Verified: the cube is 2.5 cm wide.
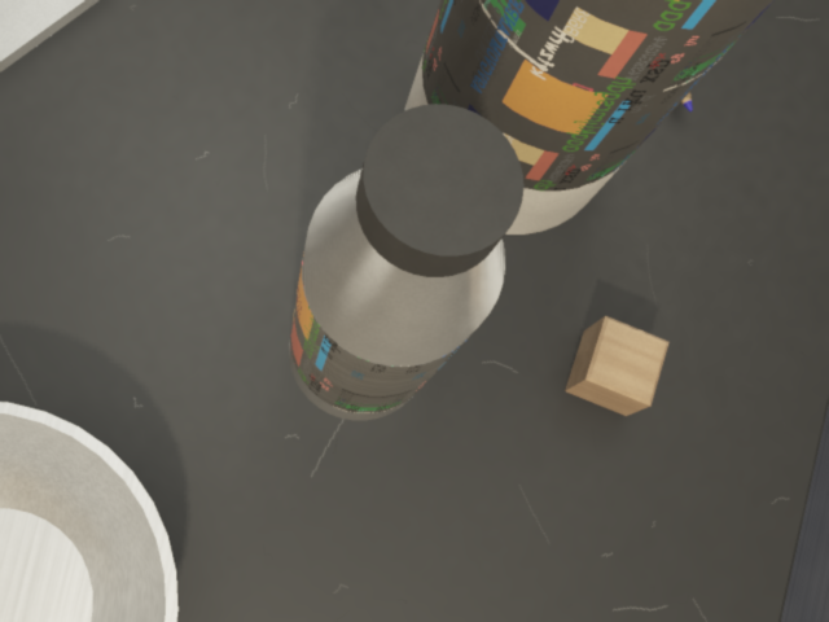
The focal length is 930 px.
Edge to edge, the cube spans 2.5 cm.
